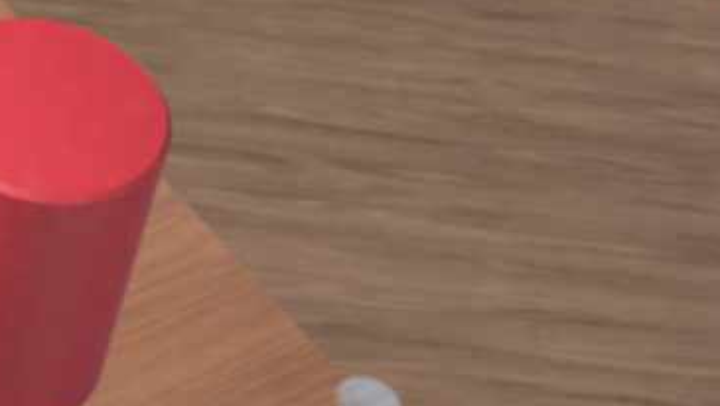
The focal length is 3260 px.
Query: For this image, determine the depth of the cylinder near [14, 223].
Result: 69.1cm.
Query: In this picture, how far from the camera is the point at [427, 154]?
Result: 270.9cm.
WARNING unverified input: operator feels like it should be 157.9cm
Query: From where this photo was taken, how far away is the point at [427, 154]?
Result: 270.9cm.
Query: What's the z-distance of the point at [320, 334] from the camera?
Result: 253.5cm.
